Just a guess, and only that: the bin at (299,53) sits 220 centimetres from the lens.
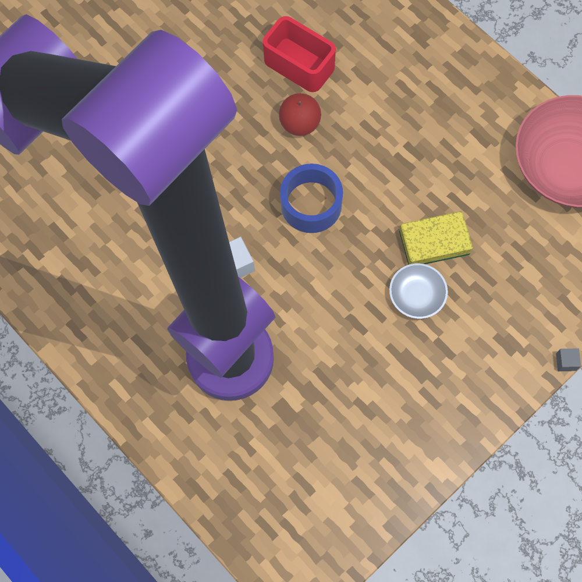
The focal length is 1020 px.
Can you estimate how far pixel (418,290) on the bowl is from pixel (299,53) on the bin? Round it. 45 centimetres
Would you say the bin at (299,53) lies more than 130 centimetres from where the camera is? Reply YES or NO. YES
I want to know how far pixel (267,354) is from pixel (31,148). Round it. 52 centimetres
